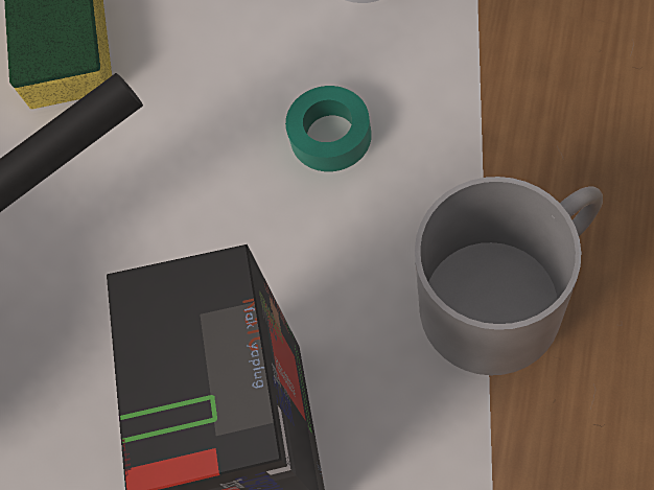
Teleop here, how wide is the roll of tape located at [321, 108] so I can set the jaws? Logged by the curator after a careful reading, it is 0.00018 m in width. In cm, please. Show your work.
0.00018 m can't be right, so I'll go by the picture.
Distance from the camera ≈ 57.5 cm
Edges: (288, 136), (368, 120)
Span in pixels = √((368 − 288)² + (136 − 120)²) = 82 px
Focal length ≈ 890 px
Physical span = distance from the camera × span in pixels / focal length = 57.5 × 82 / 890 = 5.3 cm
